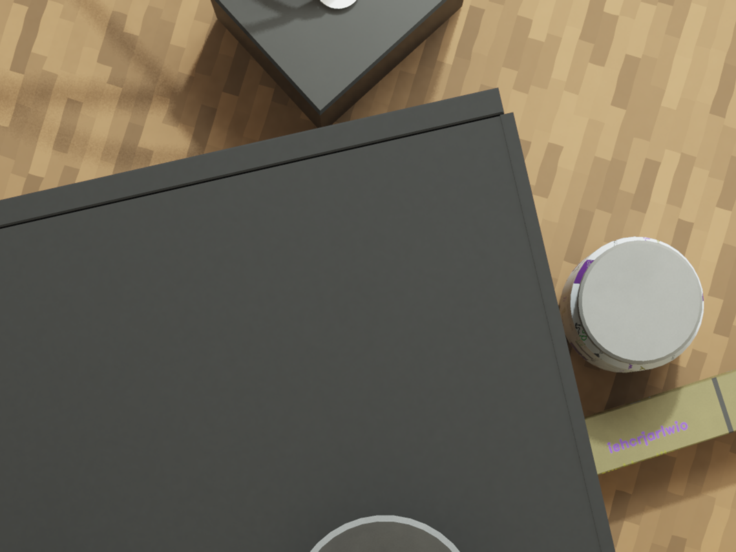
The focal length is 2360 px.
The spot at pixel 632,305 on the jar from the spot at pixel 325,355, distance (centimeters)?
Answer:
30 cm
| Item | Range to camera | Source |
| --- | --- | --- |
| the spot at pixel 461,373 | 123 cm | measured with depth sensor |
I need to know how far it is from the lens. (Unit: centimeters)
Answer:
123 cm
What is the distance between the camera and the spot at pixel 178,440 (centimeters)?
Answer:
123 cm
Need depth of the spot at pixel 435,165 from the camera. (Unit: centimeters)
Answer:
124 cm
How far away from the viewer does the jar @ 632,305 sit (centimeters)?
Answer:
147 cm
